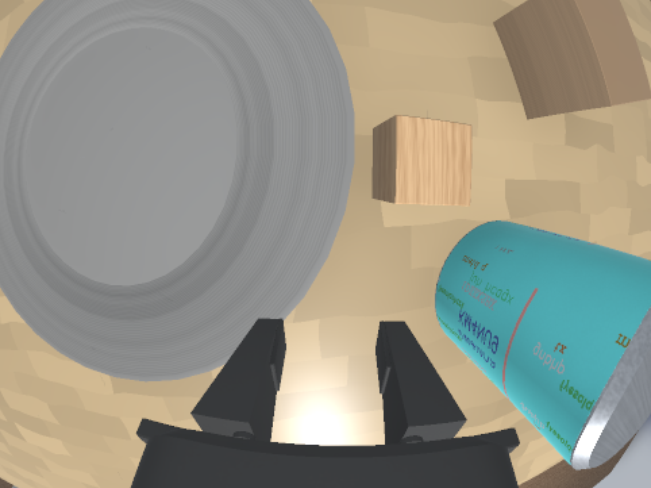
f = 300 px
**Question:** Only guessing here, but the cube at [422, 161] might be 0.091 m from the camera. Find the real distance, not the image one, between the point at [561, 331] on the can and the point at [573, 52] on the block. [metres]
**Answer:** 0.122 m.

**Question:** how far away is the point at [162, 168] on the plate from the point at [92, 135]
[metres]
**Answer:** 0.045 m.

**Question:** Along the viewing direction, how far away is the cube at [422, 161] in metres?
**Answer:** 0.104 m.

